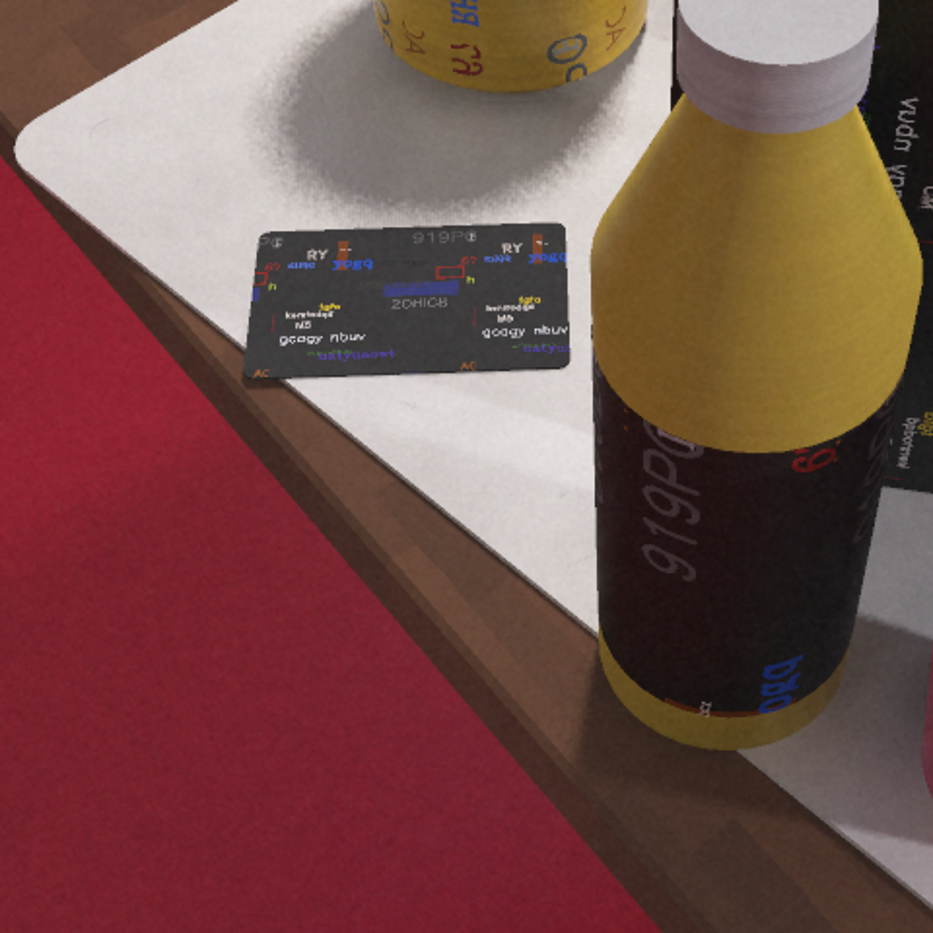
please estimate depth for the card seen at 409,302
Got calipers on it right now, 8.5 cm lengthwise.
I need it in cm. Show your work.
Real size = 8.5 cm (given)
Edges: (251, 306), (566, 295)
Size in the image = √((566 − 251)² + (306 − 295)²) = 315 px
Focal length ≈ 1710 px
Distance from the camera = focal length × real size ÷ size in the image = 1710 × 8.5 ÷ 315 = 46.1 cm
